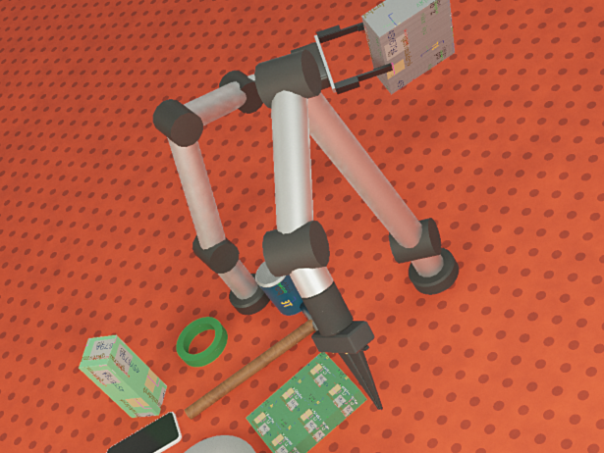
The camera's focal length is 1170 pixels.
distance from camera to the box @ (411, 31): 2.27 m
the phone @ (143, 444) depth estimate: 2.31 m
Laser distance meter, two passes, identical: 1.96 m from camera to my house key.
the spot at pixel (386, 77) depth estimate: 2.37 m
